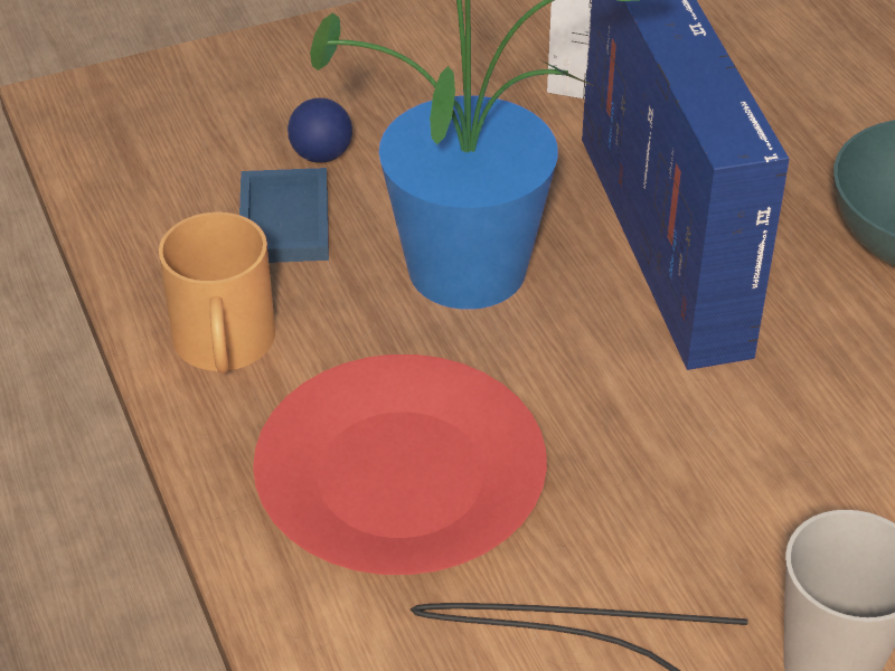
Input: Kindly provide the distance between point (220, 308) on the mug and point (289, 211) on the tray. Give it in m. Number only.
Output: 0.22
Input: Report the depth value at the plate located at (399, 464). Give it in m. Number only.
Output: 1.29
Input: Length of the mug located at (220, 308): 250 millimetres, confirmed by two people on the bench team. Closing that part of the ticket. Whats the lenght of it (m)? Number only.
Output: 0.25
